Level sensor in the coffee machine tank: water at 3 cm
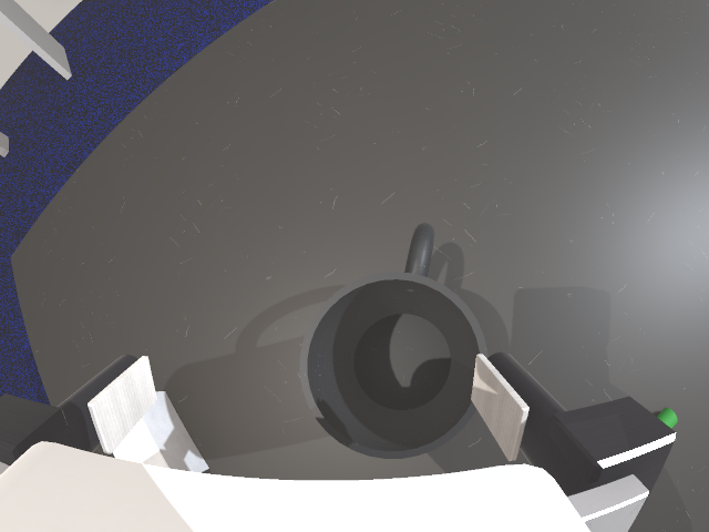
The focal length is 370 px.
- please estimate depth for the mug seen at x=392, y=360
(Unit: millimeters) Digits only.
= 237
